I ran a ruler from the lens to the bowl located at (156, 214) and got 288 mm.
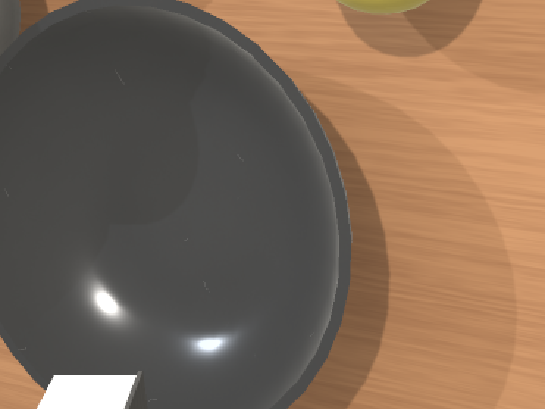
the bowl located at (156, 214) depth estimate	288 mm
